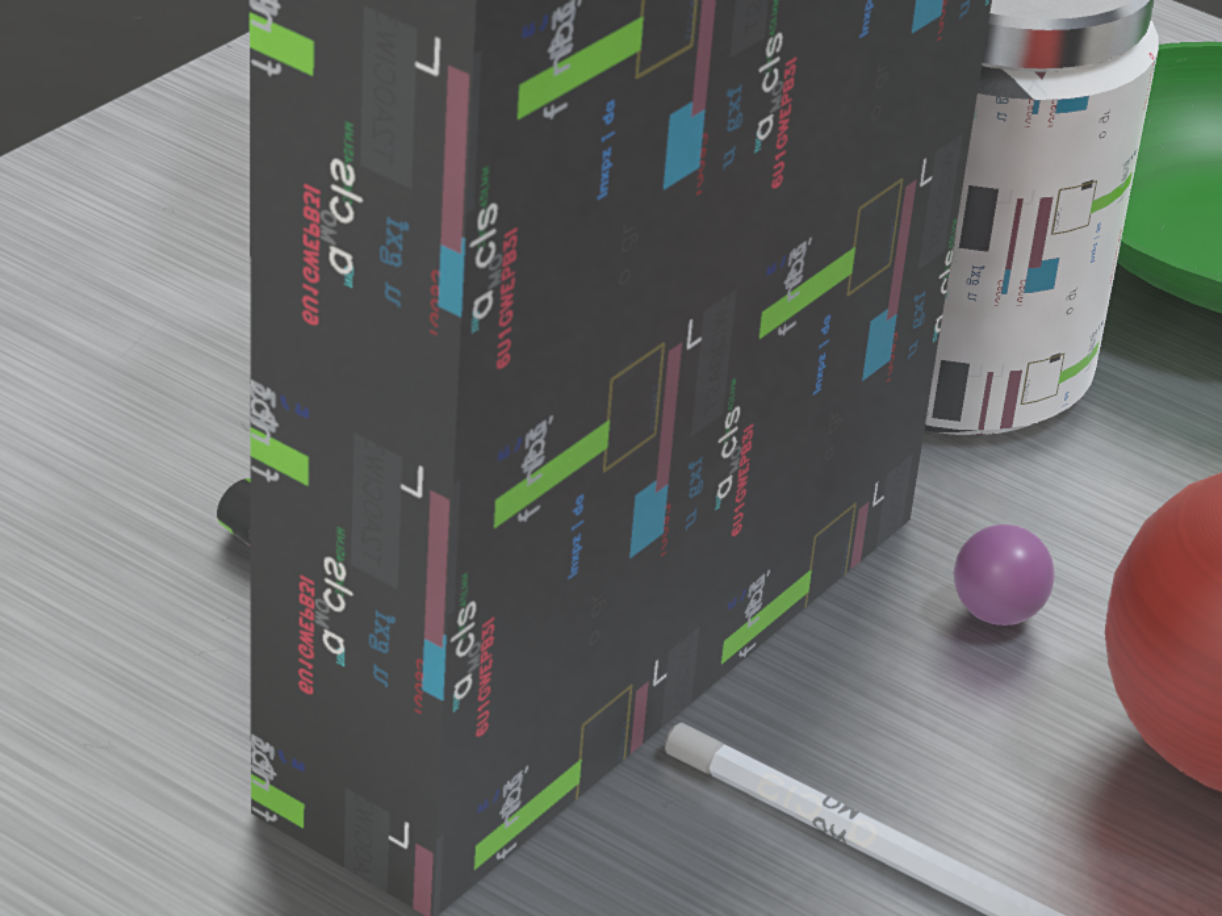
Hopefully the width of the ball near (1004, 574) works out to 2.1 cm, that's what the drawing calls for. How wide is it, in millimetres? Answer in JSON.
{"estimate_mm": 25}
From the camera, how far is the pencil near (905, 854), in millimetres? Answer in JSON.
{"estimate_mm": 700}
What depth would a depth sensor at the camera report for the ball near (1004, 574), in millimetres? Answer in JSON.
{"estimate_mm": 766}
